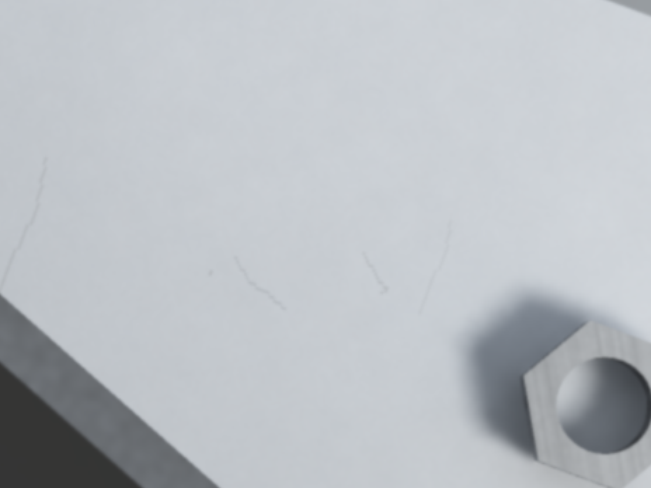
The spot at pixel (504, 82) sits 46 cm from the camera.
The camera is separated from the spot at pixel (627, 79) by 46 cm.
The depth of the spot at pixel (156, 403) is 46 cm.
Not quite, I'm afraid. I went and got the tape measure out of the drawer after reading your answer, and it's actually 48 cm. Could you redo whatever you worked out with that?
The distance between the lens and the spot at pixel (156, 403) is 48 cm.
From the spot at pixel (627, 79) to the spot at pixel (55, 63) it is 7 cm.
